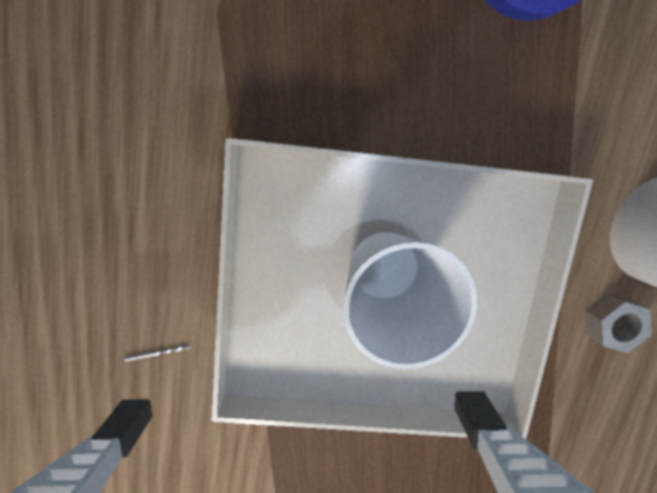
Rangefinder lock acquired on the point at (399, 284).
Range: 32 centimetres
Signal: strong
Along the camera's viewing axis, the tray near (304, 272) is 32 centimetres out.
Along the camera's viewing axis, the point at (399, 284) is 32 centimetres out.
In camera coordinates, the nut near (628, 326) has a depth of 34 centimetres.
